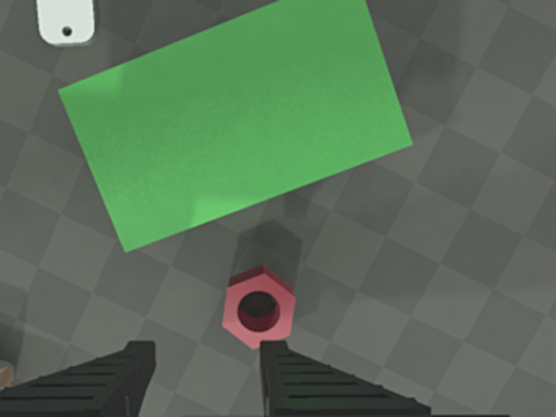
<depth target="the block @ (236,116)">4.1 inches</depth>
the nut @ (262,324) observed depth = 5.4 inches
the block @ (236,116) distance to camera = 4.1 inches
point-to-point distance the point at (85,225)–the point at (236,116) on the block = 3.2 inches
